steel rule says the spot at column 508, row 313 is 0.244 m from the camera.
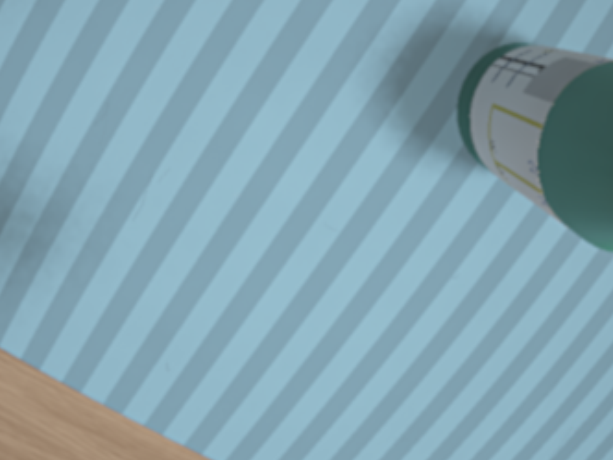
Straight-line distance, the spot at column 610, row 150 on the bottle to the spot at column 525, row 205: 0.096 m.
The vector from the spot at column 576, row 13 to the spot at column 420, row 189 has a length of 0.083 m.
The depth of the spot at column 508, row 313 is 0.244 m.
